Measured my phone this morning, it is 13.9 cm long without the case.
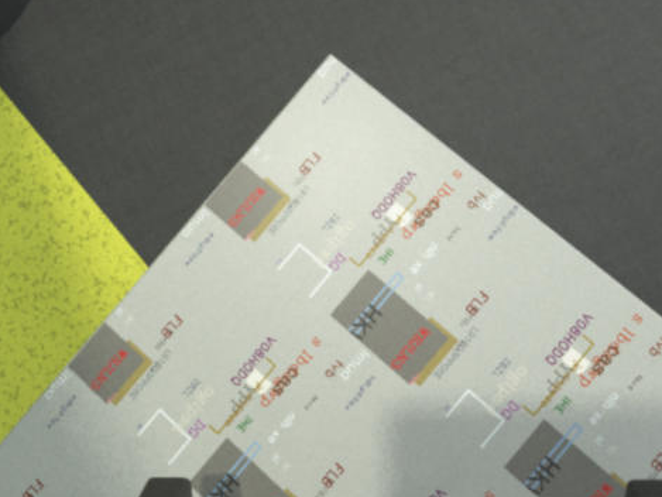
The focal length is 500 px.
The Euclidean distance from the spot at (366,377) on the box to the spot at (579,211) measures 9 cm.
